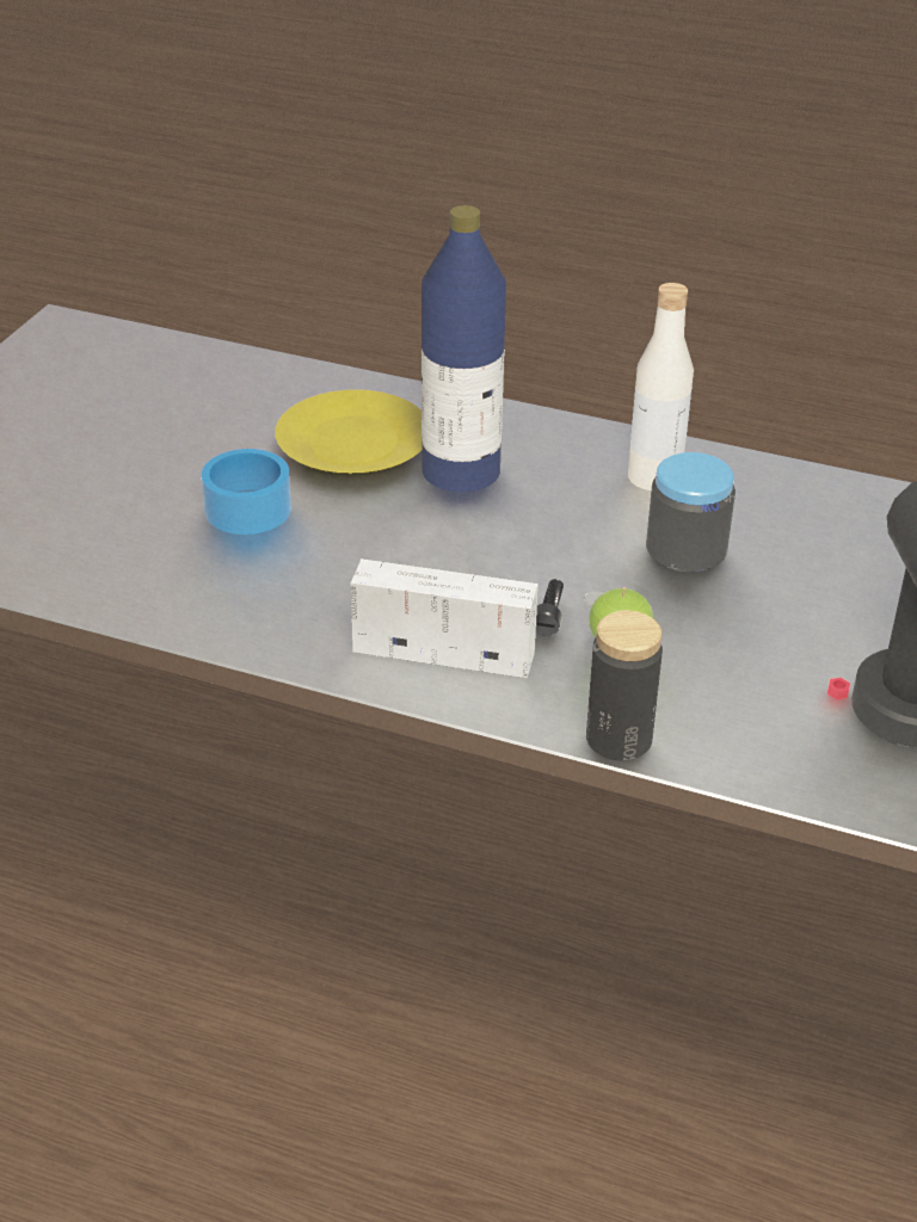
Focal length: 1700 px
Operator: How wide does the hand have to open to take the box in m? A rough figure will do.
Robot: Approximately 0.1 metres
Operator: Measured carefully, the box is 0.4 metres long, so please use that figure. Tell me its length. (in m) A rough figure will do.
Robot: 0.4 metres
